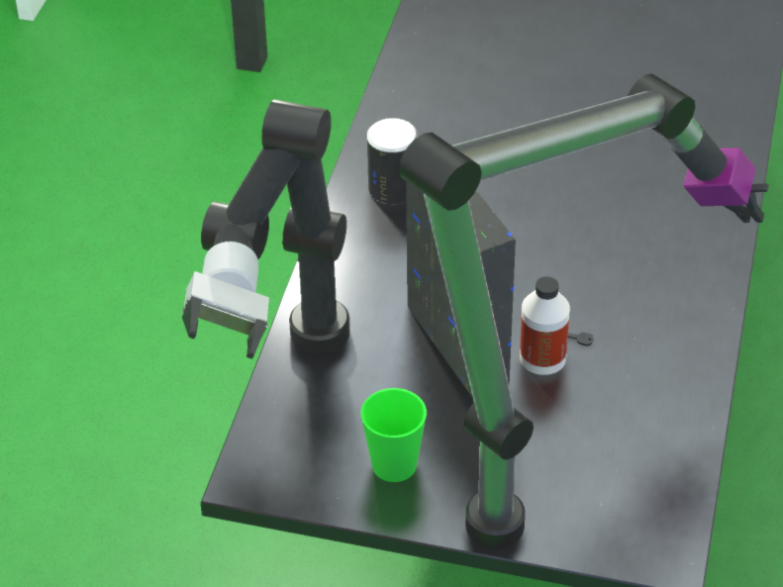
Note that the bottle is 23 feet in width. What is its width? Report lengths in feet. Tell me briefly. It looks closer to 0.2 feet, so I'd double-check that 23 feet.
